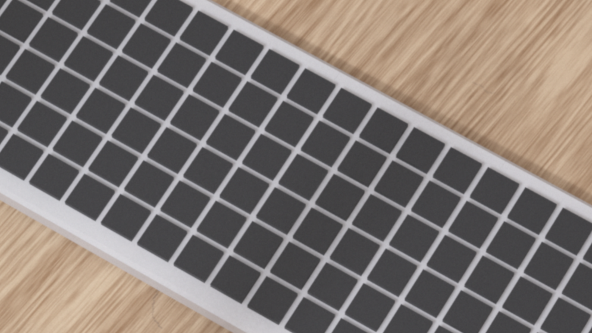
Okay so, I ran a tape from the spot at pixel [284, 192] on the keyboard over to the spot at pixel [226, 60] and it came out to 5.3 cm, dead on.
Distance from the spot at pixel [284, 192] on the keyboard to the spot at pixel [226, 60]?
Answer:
5.3 cm, going by the figure you gave.
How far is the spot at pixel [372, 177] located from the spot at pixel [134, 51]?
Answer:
It comes to 9.4 cm.
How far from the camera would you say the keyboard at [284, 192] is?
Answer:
89.7 cm.
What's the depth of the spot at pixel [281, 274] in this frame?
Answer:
The depth is 88.5 cm.
